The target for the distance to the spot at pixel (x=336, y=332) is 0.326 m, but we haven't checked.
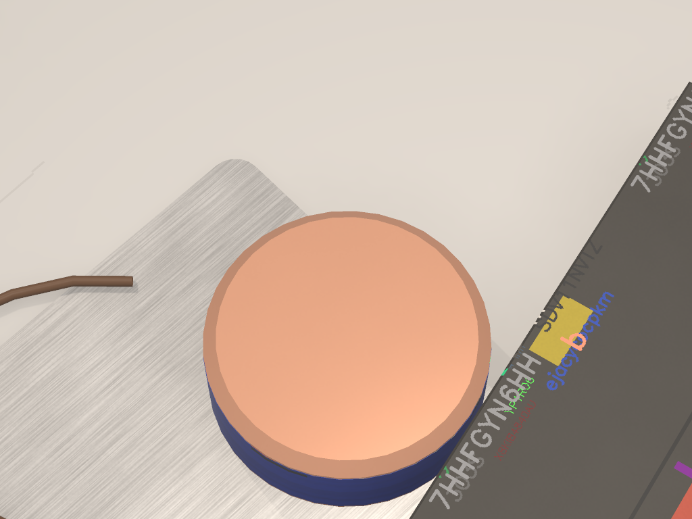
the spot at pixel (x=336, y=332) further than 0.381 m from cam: Yes
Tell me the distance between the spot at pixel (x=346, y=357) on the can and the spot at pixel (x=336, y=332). 0.009 m
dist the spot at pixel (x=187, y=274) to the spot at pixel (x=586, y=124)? 0.14 m
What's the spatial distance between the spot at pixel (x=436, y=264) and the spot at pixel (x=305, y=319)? 0.043 m
